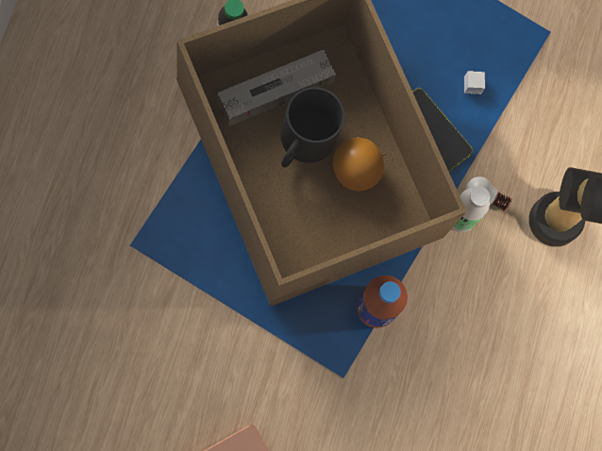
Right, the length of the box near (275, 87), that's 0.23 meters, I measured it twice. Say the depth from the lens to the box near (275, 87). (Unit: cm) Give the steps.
Real size = 23.0 cm (from the question)
Opposite edges: (221, 110), (331, 65)
Size in the image = √((331 - 221)² + (110 - 65)²) = 119 px
Focal length ≈ 1270 px
Depth = focal length · real size / size in the image = 1270 · 23.0 / 119 = 245.5 cm
